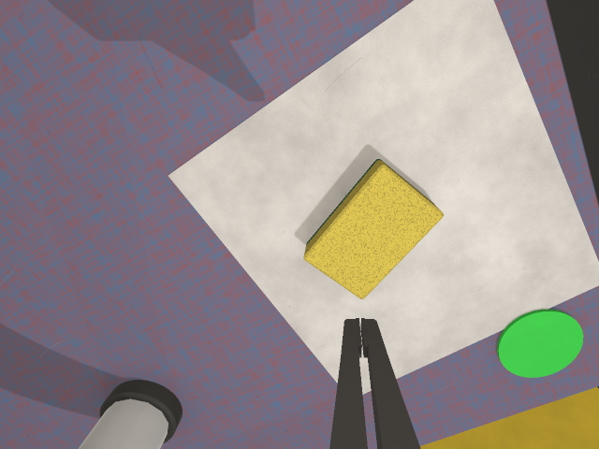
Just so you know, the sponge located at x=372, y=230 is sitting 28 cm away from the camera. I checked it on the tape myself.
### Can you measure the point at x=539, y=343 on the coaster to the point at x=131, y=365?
It comes to 45.8 cm.

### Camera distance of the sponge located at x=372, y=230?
It's 28 cm, as stated.

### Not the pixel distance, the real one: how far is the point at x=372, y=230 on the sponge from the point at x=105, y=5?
Straight line: 27.6 cm.

